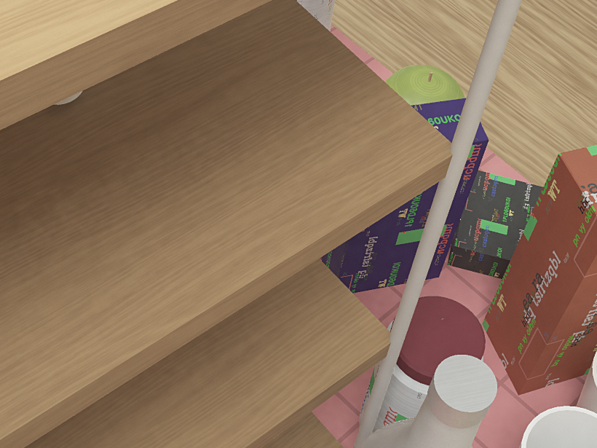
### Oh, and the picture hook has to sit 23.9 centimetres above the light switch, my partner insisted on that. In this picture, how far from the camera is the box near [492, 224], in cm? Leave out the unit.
90.8

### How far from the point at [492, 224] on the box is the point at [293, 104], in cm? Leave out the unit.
43.1

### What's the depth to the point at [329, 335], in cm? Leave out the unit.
64.2

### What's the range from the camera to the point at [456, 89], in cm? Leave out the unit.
94.3

